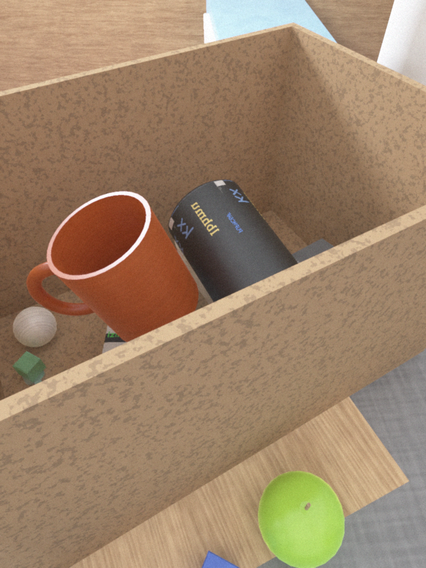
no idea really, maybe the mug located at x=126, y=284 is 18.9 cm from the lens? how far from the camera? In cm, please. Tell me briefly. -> Estimated at 24.8 cm.
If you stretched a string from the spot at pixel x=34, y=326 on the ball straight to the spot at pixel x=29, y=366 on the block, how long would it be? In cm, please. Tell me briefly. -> Looks like 3.7 cm.
